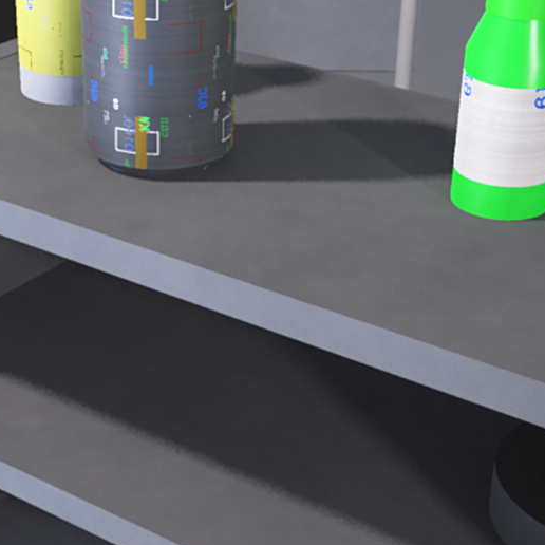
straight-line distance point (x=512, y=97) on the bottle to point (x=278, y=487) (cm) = 21.3
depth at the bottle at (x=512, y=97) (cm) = 57.8
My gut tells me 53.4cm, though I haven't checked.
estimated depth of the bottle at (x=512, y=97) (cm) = 57.8
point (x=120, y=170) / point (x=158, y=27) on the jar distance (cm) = 7.2
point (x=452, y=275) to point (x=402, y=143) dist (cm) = 13.7
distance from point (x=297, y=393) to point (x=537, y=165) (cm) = 20.5
